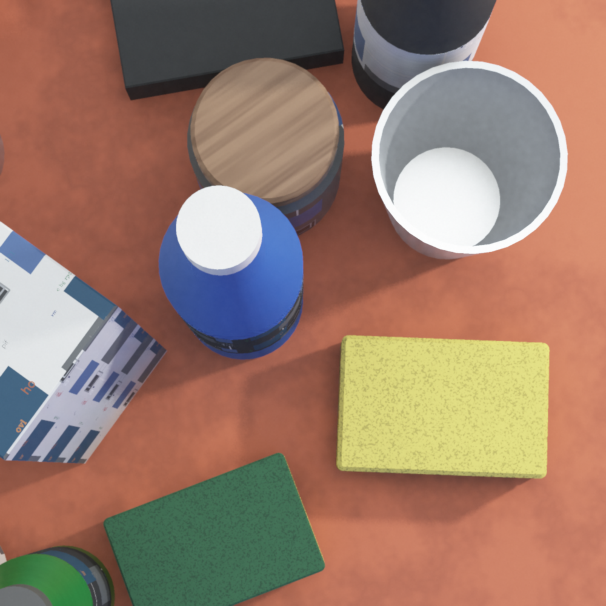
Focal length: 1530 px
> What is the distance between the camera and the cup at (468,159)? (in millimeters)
~775mm
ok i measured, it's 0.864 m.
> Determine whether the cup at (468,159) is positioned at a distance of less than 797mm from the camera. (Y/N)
N
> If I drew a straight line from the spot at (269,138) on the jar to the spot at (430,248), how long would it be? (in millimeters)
~99mm
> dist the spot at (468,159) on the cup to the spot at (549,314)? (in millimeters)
~99mm
